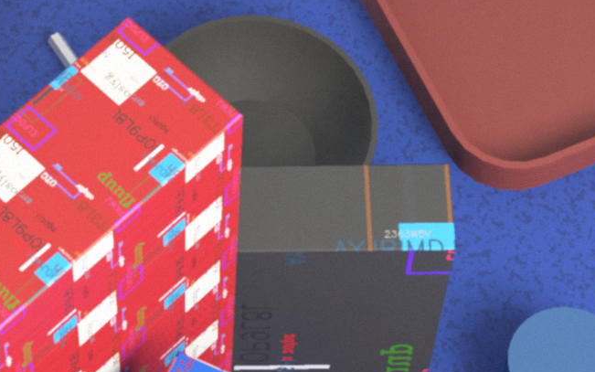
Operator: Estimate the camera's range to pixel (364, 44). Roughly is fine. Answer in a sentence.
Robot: I'd estimate 123 cm.
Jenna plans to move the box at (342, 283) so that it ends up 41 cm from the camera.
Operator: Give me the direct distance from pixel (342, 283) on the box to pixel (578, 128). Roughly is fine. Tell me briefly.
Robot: Around 24 cm, point to point.
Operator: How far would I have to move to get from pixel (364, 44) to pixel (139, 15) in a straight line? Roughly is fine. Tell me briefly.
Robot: Around 11 cm.
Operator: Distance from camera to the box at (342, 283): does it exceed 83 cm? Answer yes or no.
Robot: yes
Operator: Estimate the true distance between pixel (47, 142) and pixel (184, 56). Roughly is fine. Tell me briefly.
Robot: ~33 cm
